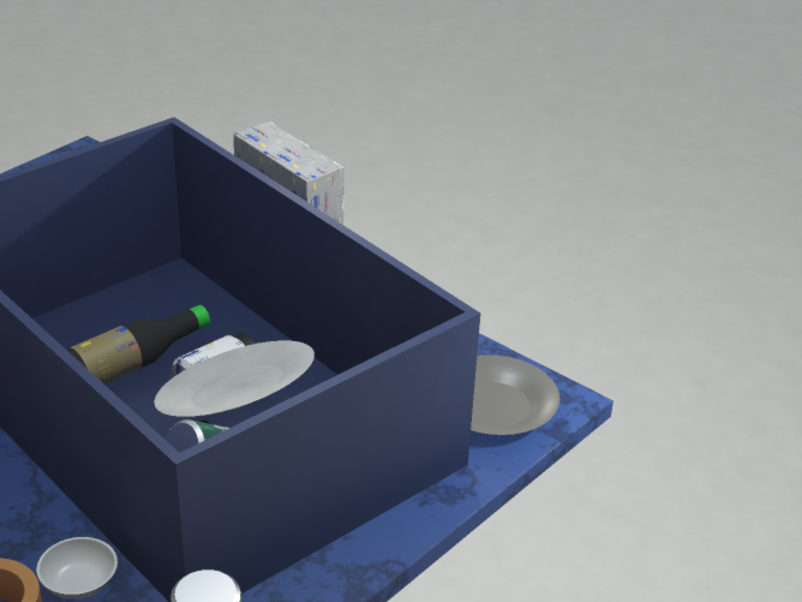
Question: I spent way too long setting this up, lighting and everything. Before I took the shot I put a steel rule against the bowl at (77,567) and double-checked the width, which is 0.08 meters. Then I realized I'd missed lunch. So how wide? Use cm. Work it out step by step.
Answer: Real span: about 8.0 cm (from the question)
Answer: 8.0 cm
